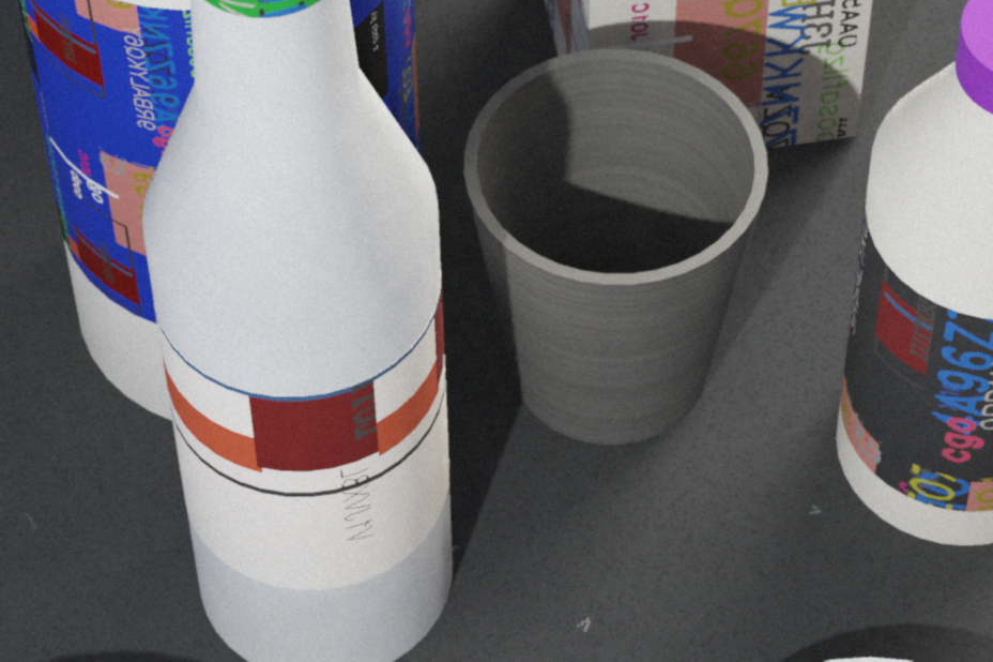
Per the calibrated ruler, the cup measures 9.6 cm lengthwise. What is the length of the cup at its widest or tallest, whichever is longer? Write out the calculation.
Real size ≈ 9.6 cm (from the question)
No estimate is needed, so the answer is 9.6 cm.
